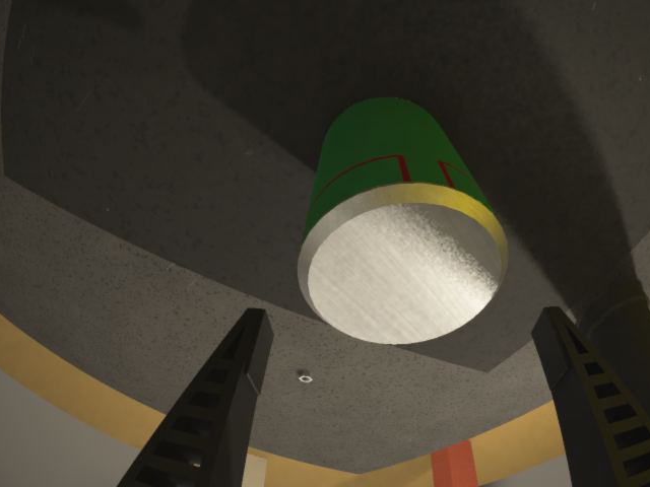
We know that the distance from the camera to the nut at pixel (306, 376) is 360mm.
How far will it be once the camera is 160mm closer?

That would be 200mm.

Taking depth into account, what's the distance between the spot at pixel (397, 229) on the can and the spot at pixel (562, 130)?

I get 169mm.

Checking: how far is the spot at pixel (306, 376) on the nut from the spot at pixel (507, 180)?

It comes to 285mm.

